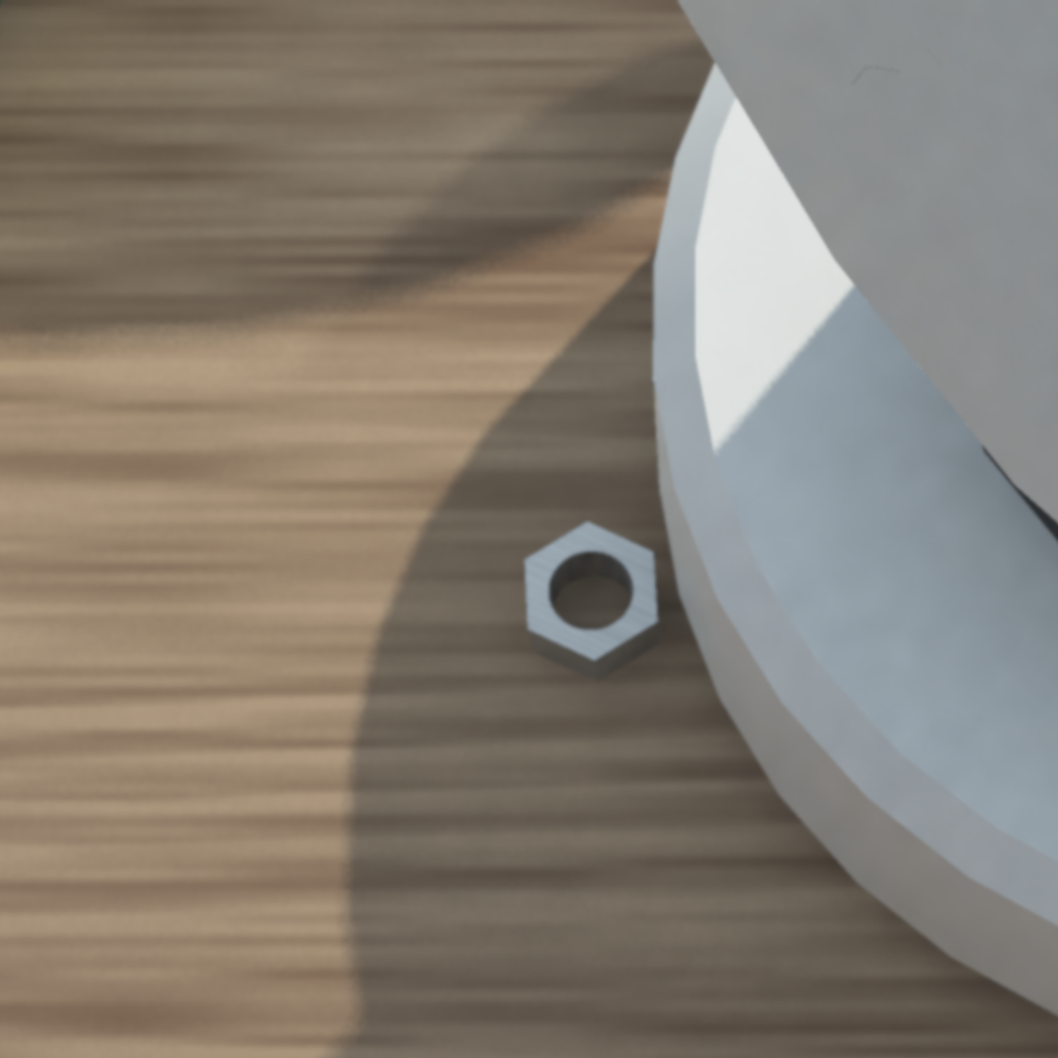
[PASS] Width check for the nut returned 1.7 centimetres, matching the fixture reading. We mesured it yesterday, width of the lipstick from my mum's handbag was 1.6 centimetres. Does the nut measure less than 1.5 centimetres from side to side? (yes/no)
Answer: No
